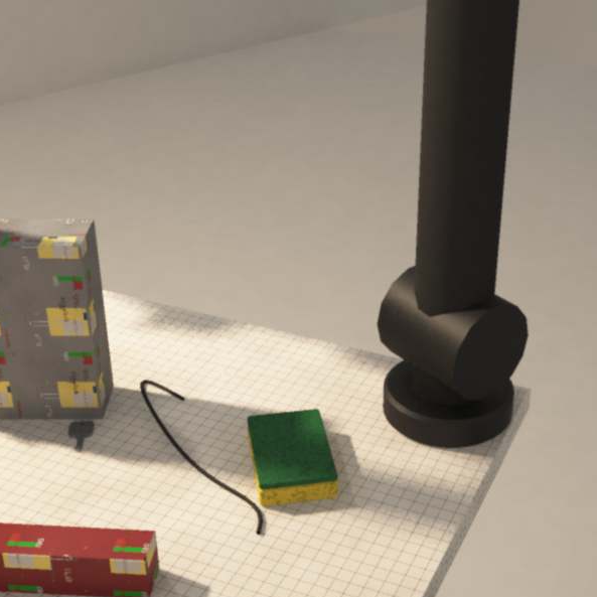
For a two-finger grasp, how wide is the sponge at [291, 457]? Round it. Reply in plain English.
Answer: Approximately 8 cm.
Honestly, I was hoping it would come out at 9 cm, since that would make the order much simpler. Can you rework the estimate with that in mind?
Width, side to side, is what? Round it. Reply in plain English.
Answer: Around 8 cm across.
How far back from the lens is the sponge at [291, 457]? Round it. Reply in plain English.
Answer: 107 cm or so.
